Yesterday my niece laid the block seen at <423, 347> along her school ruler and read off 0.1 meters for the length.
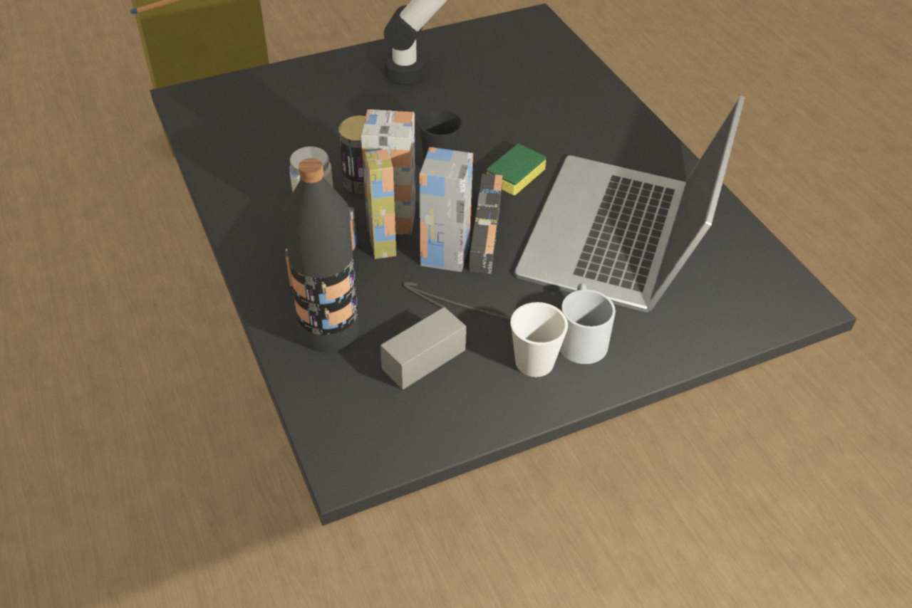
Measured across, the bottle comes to 0.07 meters.
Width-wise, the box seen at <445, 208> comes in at 0.06 meters.
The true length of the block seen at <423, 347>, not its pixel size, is 0.1 meters.
